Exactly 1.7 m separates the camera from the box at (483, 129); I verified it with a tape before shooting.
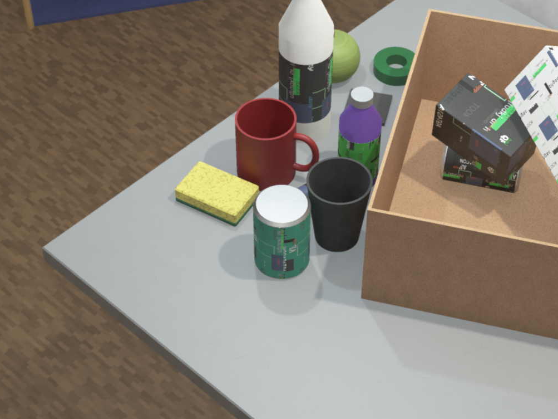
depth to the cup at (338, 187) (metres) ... 1.8
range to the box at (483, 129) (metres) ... 1.7
